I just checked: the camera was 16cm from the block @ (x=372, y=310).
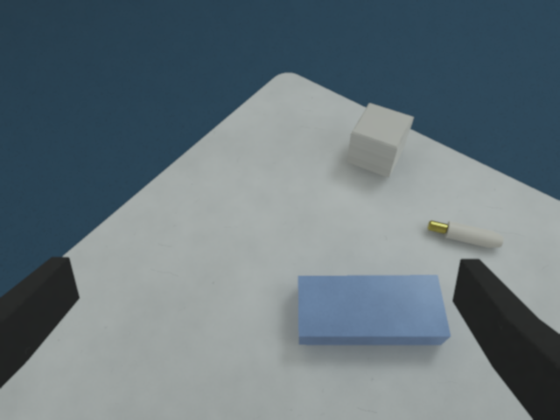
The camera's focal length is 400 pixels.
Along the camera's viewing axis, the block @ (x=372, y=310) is 16cm out.
